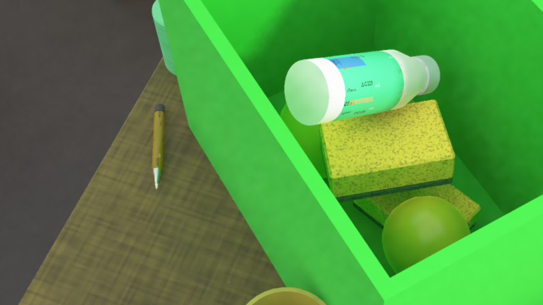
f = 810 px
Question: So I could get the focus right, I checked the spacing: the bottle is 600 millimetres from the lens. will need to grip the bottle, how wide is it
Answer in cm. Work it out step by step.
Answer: Depth ~ 60.0 cm (as stated)
Endpoints: (357, 53), (367, 114)
Span in the image = sqrt((367 - 357)**2 + (114 - 53)**2) = 62 px
Actual span = depth * span in the image / focal length = 60.0 * 62 / 810 = 4.6 cm
